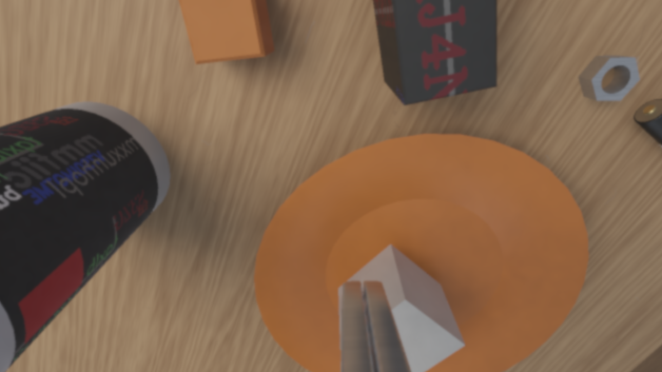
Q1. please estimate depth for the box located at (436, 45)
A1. 0.115 meters

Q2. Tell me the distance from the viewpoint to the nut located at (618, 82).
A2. 0.168 meters

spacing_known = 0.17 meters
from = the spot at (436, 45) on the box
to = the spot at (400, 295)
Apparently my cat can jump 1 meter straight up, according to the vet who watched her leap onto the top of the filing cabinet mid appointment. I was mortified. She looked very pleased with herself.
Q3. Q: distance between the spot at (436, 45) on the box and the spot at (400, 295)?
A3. 0.17 meters

